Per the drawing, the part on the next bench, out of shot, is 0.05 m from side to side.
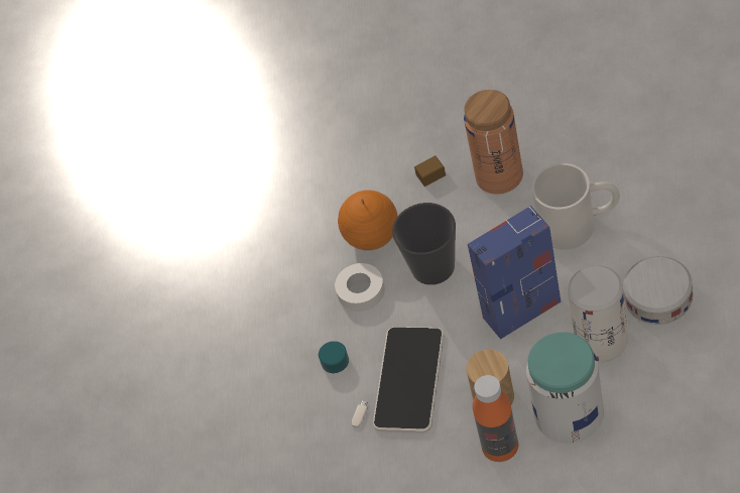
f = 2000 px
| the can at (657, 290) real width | 0.08 m |
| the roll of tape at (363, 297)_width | 0.06 m |
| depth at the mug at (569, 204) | 2.62 m |
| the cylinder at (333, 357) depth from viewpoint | 2.54 m |
